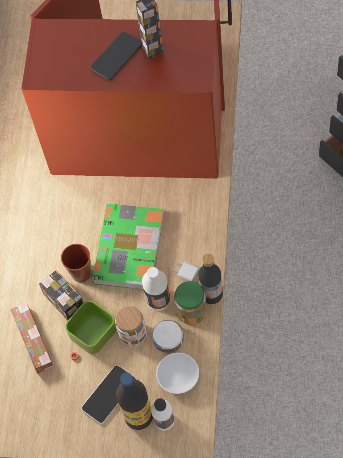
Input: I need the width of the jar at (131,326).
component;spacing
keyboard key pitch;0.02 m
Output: 0.08 m
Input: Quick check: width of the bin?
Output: 0.12 m
